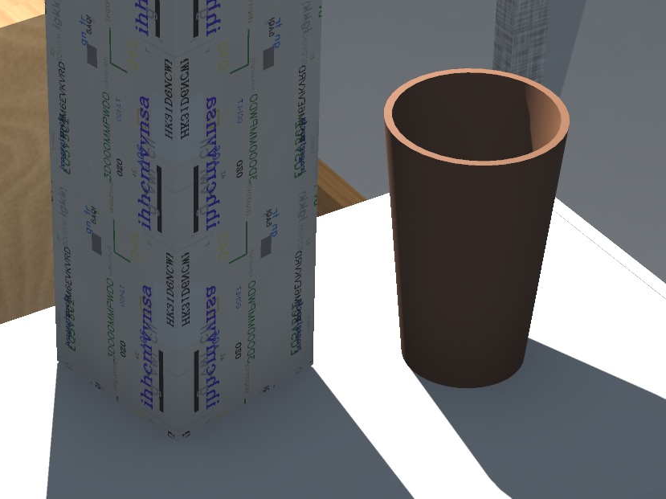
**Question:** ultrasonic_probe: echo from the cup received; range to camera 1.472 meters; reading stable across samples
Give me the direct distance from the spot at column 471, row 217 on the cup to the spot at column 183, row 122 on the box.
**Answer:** 0.167 meters

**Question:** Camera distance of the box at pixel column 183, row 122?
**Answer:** 1.405 meters

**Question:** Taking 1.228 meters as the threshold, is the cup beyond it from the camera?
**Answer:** yes

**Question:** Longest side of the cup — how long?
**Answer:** 0.168 meters

